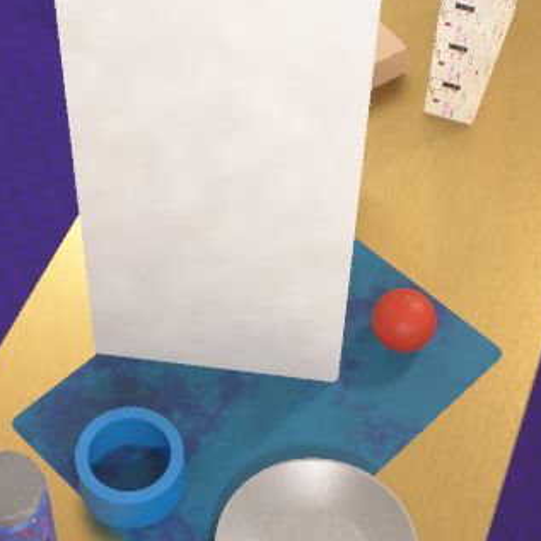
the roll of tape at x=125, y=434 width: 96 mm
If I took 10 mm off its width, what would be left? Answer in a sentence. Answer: That would be 86 mm.
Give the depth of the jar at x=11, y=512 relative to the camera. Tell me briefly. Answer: Depth: 1195 mm.
